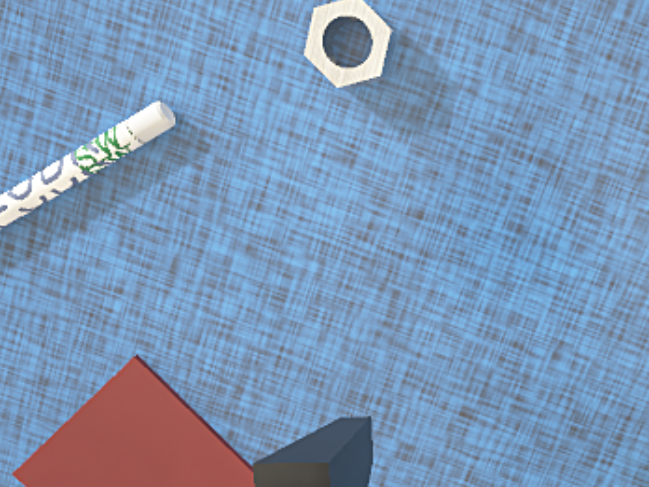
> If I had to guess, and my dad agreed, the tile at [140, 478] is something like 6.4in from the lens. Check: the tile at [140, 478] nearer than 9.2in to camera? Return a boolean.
false
